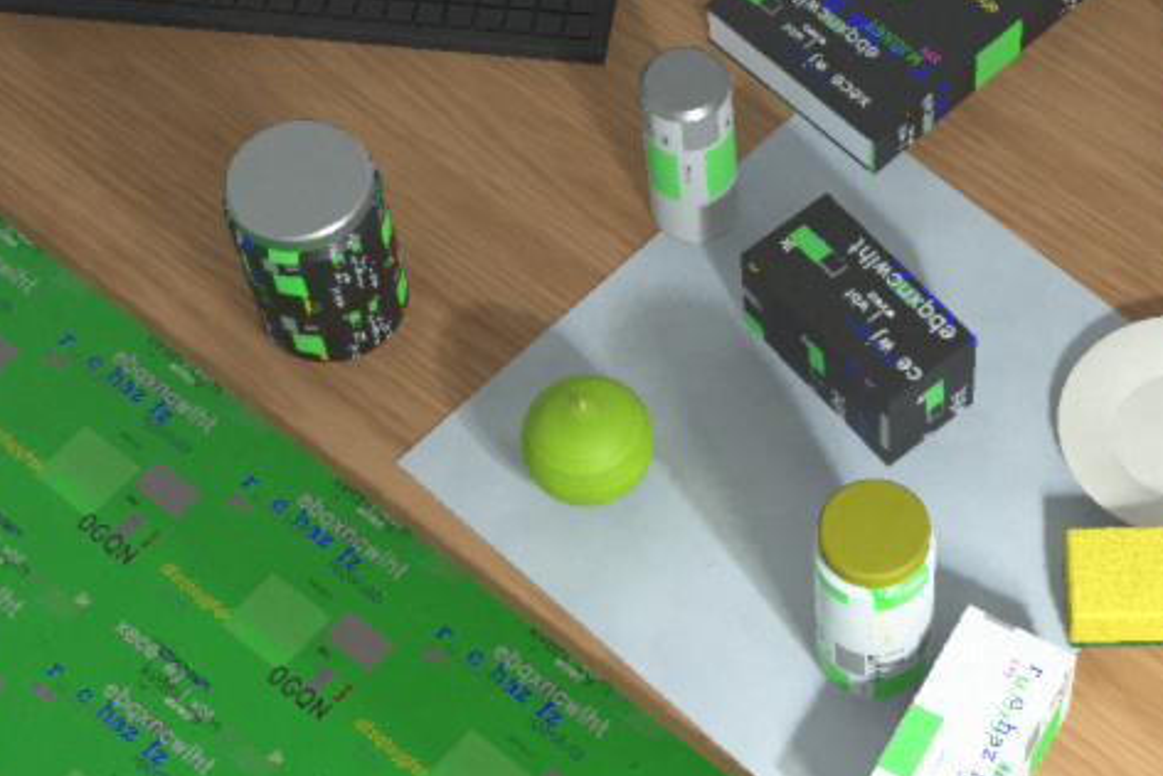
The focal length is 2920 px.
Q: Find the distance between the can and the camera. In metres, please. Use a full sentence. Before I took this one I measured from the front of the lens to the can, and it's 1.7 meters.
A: The camera sees the can at a depth of 1.7 meters.
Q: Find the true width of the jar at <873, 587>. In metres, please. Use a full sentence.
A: The width across the jar at <873, 587> works out to 0.06 meters.
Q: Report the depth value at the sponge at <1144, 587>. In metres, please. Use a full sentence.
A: The camera is separated from the sponge at <1144, 587> by 1.63 meters.
